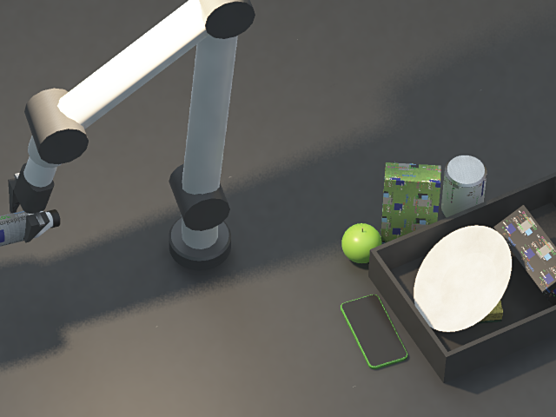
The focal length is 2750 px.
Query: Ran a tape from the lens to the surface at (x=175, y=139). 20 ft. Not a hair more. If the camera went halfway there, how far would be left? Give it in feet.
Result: 10 ft
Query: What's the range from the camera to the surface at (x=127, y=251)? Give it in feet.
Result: 19.3 ft
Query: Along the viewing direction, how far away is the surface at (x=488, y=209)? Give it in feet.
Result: 19.3 ft
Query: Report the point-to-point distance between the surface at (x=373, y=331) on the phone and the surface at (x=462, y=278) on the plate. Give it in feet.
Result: 0.7 ft
